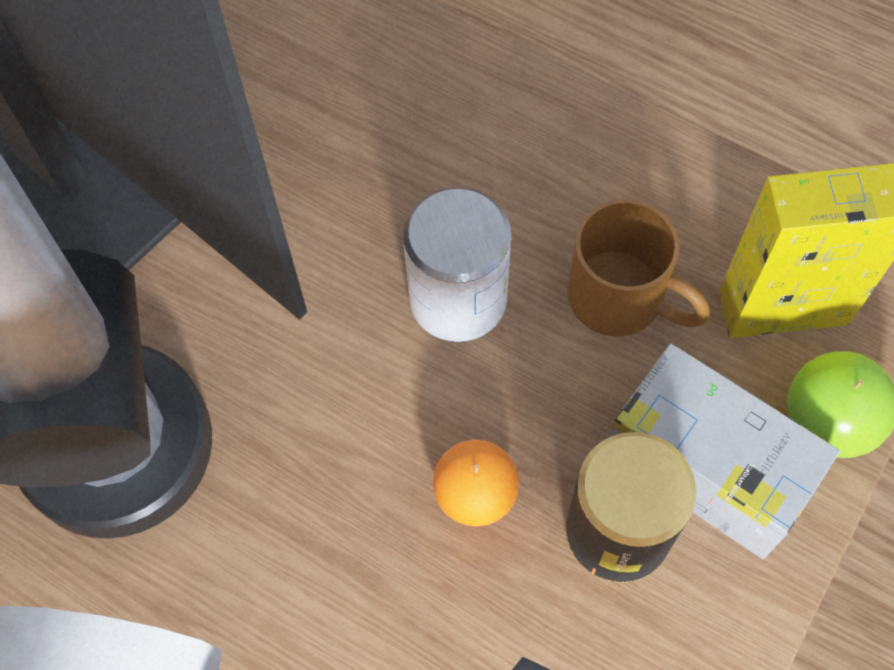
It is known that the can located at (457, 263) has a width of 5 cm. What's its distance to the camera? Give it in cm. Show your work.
Real span = 5.0 cm, as given
Edges: (406, 264), (508, 264)
Apparent span = 508 − 406 = 102 px
Focal length ≈ 1240 px
Depth = focal length × real span / apparent span = 1240 × 5.0 / 102 = 60.8 cm
